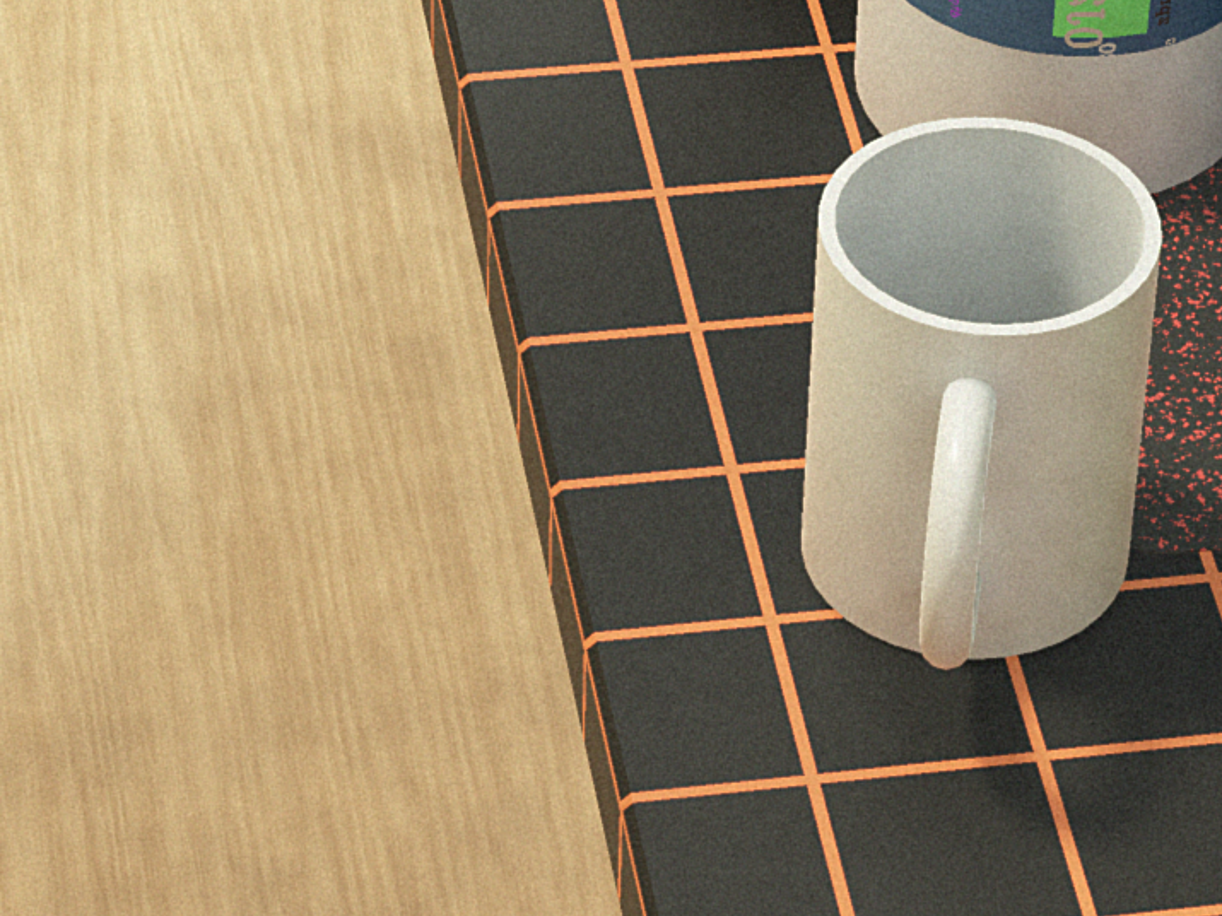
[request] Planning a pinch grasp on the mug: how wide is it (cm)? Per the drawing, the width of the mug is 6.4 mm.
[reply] About 6.4 cm, going by the photo. Is 6.4 mm a typo?
